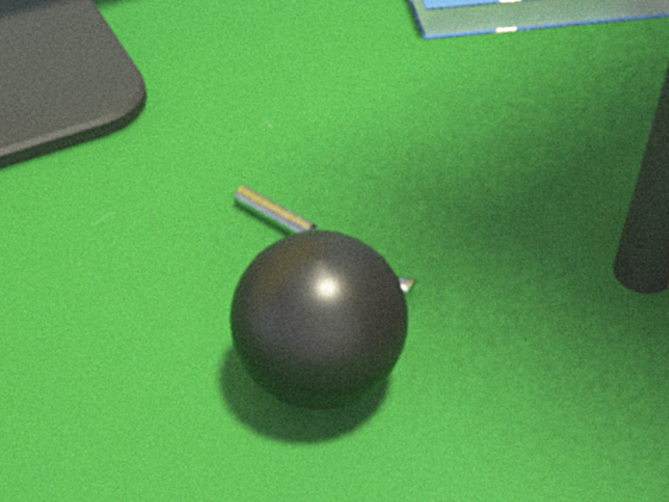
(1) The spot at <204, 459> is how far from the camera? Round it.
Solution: Approximately 32 centimeters.
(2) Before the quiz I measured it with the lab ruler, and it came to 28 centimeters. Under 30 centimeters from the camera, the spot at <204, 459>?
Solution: Yes.
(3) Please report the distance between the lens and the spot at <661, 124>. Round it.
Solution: Approximately 28 centimeters.
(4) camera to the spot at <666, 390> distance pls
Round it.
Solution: Approximately 30 centimeters.
